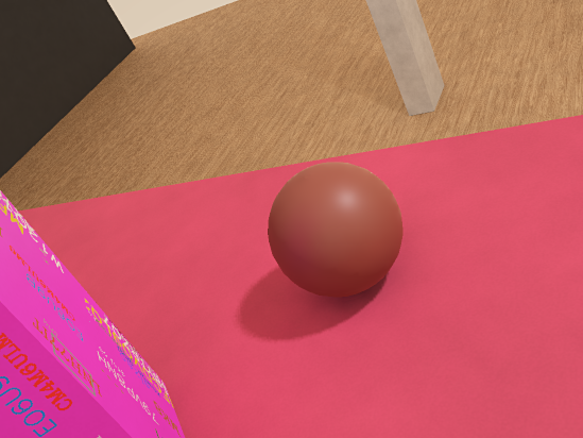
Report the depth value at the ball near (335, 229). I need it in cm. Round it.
18

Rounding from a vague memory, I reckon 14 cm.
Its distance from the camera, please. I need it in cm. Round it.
18

